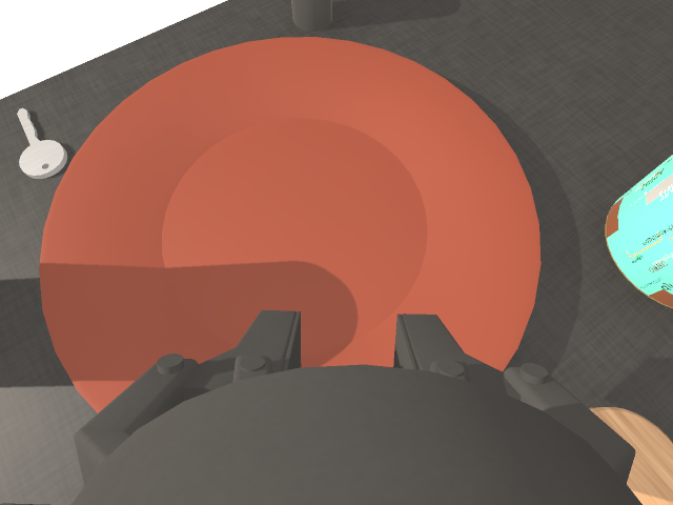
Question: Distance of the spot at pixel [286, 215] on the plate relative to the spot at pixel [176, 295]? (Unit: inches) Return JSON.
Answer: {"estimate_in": 2.8}

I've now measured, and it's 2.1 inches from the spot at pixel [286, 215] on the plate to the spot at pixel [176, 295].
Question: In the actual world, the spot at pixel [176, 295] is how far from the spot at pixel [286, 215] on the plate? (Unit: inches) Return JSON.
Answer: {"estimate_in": 2.1}

